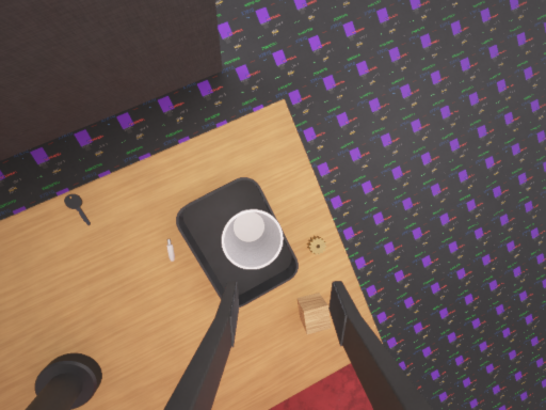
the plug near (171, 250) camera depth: 393mm
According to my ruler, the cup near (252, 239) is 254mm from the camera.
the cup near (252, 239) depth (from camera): 254mm
